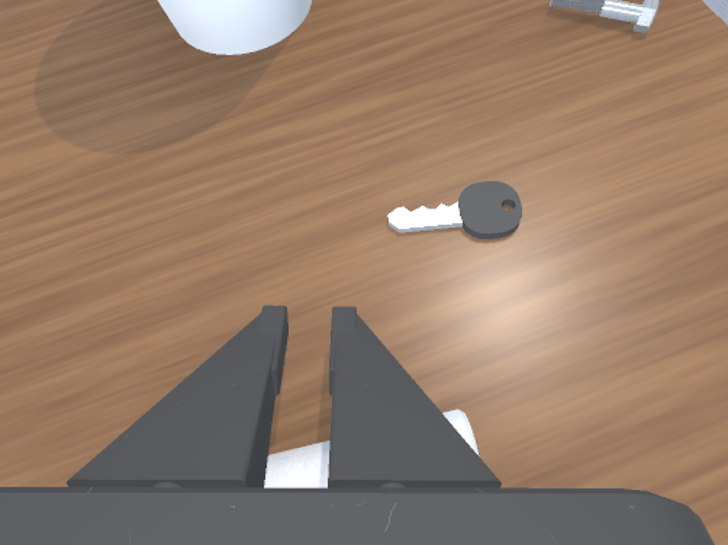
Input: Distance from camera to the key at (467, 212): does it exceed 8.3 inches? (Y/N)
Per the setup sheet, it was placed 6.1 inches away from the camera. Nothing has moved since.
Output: N
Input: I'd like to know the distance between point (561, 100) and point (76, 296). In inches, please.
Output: 6.6
